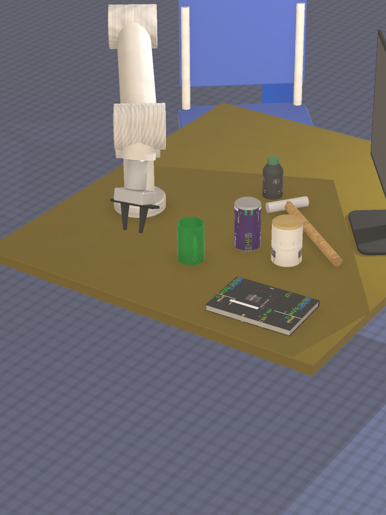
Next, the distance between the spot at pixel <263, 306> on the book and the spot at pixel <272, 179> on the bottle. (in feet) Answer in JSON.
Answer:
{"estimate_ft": 1.8}
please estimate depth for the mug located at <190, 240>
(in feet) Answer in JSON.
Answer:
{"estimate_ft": 11}
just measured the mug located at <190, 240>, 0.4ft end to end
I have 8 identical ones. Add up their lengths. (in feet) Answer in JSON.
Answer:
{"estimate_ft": 3.2}
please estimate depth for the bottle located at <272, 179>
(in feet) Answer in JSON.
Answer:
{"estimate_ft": 12.6}
